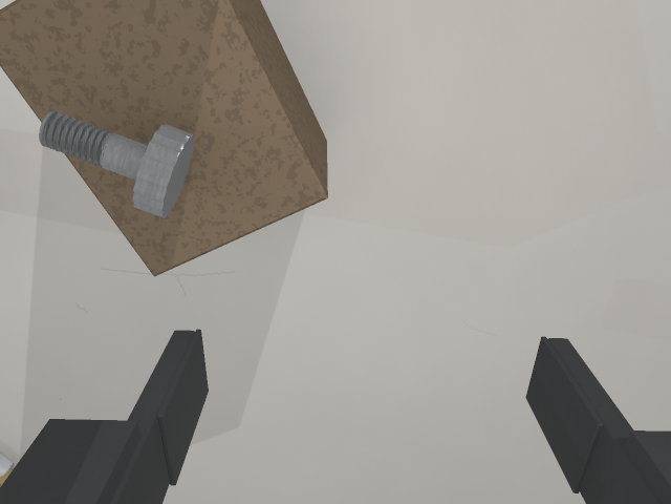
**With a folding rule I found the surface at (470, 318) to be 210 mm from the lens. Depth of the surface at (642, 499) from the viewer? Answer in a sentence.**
The surface at (642, 499) is at a depth of 79 mm.

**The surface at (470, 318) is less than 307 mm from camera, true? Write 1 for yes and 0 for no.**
1

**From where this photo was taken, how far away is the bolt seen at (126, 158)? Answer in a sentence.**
The camera sees the bolt seen at (126, 158) at a depth of 98 mm.

